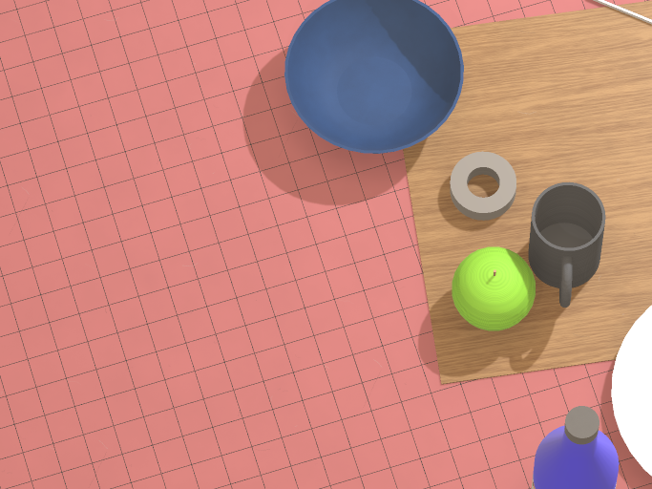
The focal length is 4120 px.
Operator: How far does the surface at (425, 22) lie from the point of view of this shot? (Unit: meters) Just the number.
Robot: 4.02
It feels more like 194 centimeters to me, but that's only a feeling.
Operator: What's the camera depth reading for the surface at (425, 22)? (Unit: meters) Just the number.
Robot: 4.02
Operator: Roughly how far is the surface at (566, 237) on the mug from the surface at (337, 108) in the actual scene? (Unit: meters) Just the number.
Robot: 0.26
